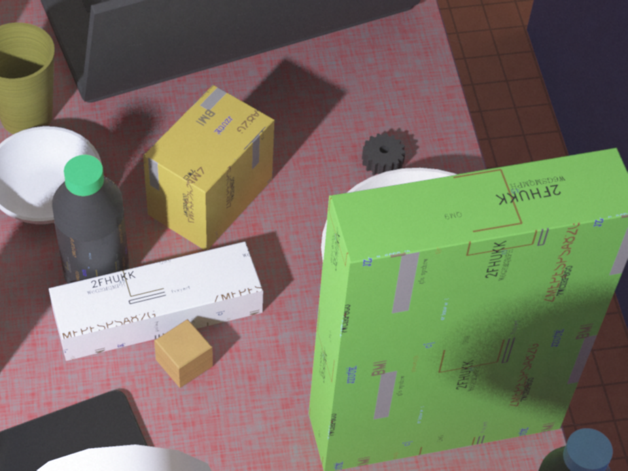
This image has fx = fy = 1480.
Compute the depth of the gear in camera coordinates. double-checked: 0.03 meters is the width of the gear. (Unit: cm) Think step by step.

Real span = 3.0 cm (given)
Edge pixels: (362, 155), (404, 151)
Apparent span = sqrt((404 - 362)^2 + (155 - 151)^2) = 42 px
Distance from the camera = focal length * real span / apparent span = 1480 * 3.0 / 42 = 105.7 cm
